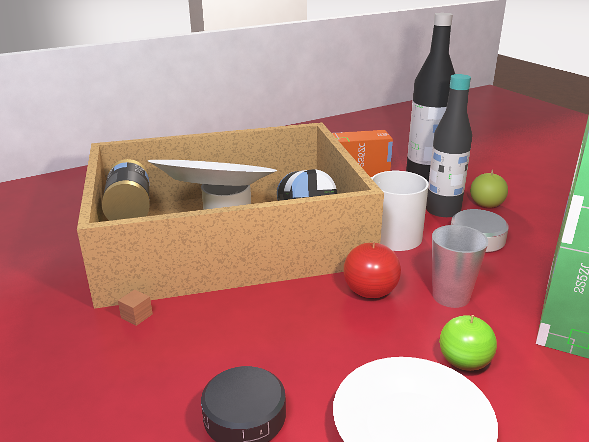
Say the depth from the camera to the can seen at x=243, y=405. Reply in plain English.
About 22.3 inches from the camera.

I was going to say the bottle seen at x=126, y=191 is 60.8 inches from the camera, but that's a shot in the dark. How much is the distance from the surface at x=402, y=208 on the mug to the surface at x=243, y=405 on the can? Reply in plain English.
Close to 15.9 inches.

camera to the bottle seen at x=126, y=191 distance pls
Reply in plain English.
31.1 inches or so.

